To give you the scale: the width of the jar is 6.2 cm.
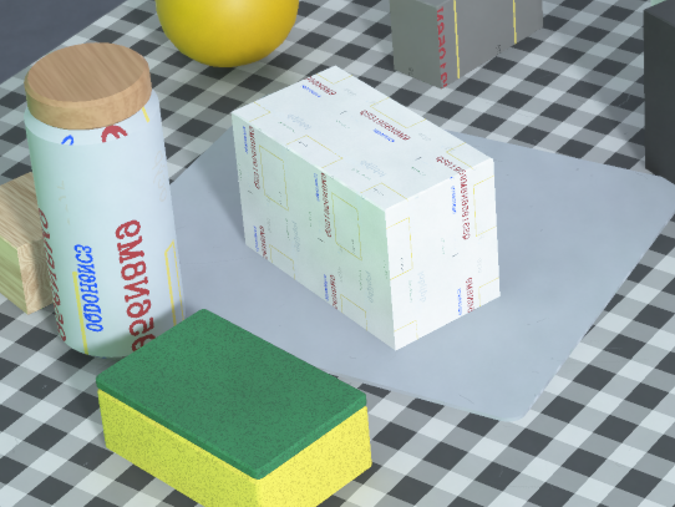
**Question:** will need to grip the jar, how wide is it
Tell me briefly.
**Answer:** For the jar, the width is 6.2 cm.

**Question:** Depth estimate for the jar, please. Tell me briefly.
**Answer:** Seen from the camera, the jar lies at a depth of 115 cm.

